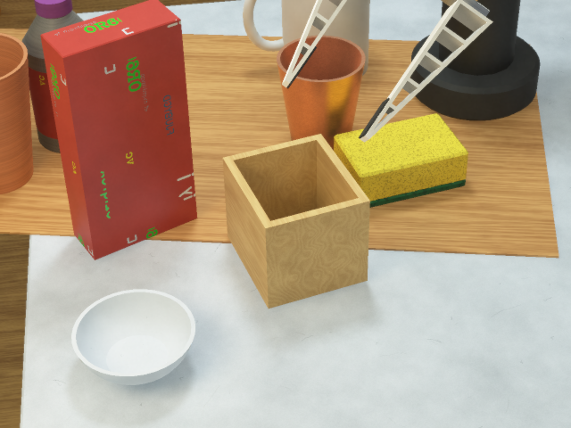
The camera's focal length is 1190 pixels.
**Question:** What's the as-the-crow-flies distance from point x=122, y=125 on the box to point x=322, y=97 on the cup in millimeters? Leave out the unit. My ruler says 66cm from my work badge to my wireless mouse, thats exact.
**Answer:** 188

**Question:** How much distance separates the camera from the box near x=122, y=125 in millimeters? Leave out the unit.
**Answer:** 872

